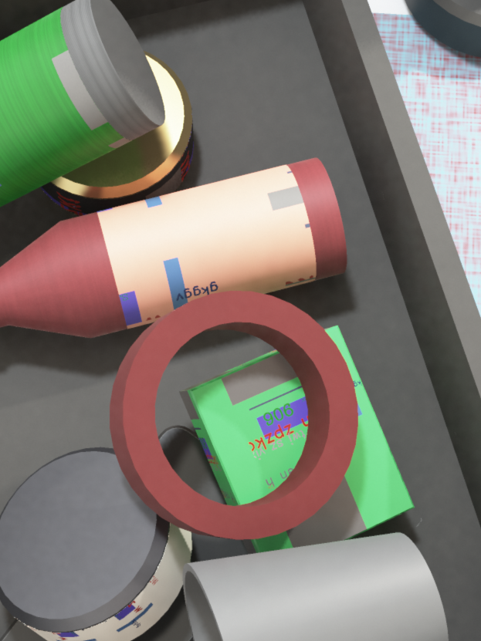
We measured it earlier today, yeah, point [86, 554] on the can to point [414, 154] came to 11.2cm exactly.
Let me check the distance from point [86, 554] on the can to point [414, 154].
It comes to 11.2cm.

